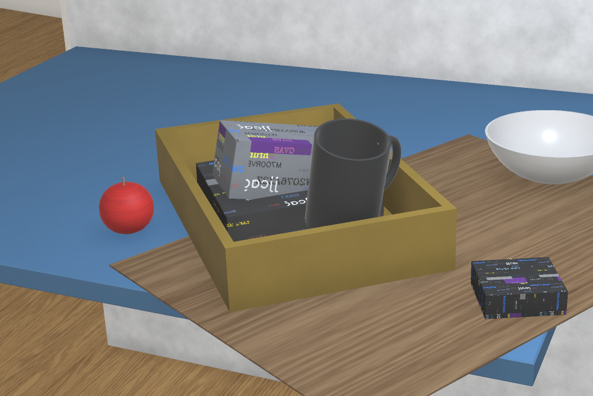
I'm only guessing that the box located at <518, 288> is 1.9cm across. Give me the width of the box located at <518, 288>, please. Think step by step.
Depth ≈ 112.7 cm
Edges: (473, 290), (564, 285)
Size in the image = sqrt((564 - 473)^2 + (290 - 285)^2) = 91 px
Focal length ≈ 1090 px
Actual size = depth * size in the image / focal length = 112.7 * 91 / 1090 = 9.4 cm
